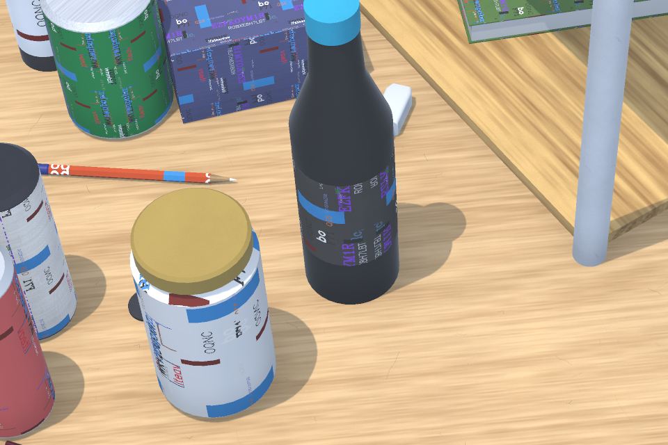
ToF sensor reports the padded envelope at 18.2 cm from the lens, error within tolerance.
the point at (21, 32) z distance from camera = 120.3 cm
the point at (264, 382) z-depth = 103.1 cm
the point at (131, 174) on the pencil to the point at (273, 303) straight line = 14.3 cm
